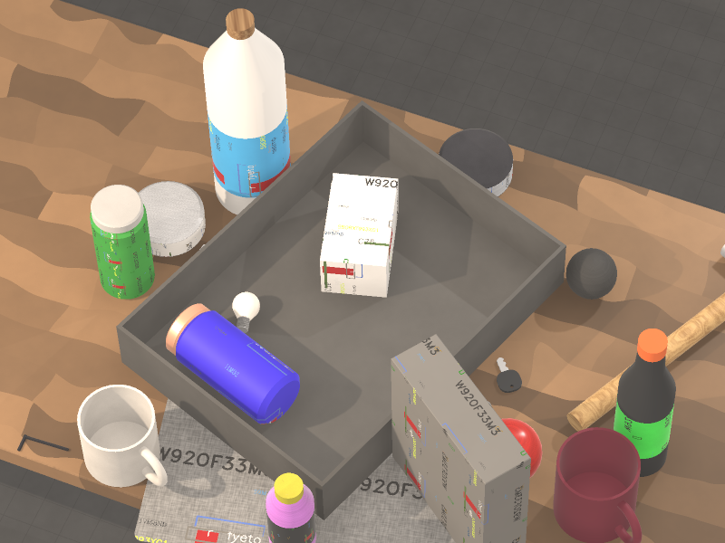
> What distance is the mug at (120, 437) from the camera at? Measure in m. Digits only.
3.26
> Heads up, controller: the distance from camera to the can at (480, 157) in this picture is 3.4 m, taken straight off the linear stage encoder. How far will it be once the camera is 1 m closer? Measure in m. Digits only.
2.4
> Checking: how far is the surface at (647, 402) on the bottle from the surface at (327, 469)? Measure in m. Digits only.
0.36
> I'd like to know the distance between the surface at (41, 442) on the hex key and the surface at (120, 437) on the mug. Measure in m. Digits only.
0.09
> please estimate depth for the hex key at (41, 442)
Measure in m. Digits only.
3.25
